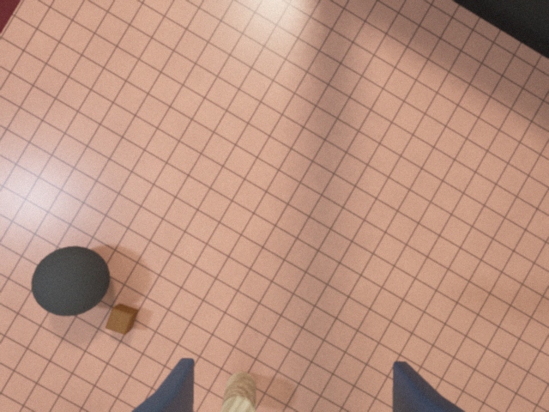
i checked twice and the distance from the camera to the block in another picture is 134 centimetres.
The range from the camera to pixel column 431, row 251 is 40 centimetres.
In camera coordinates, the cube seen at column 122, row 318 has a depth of 37 centimetres.
